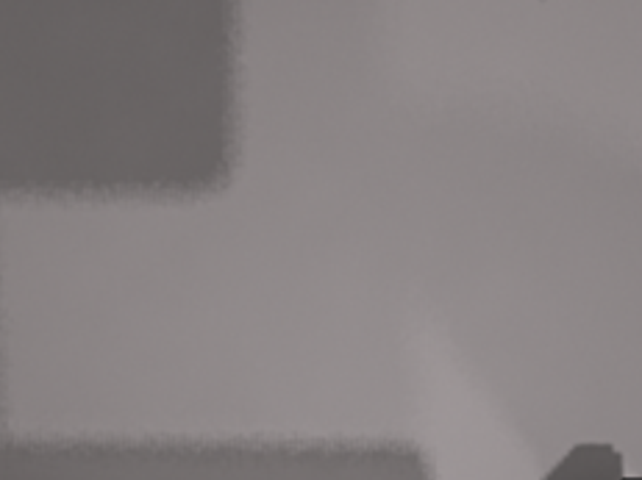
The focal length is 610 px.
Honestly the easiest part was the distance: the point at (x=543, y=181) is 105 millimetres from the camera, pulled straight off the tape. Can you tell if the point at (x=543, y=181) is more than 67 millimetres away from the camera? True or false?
true
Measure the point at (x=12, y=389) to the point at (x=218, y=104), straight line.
56 millimetres
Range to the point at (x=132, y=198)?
The camera is 97 millimetres from the point at (x=132, y=198).
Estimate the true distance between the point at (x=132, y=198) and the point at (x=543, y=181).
Straight line: 66 millimetres.
